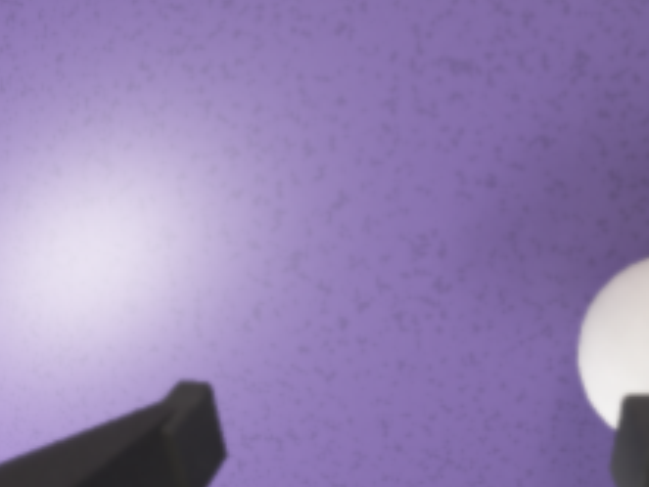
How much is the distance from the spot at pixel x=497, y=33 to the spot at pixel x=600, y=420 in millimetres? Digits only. 98
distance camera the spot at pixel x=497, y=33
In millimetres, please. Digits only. 102
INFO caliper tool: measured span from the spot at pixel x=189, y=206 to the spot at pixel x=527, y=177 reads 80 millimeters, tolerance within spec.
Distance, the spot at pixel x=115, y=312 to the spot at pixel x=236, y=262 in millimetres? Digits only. 44
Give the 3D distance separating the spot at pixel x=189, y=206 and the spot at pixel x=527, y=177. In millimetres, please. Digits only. 80
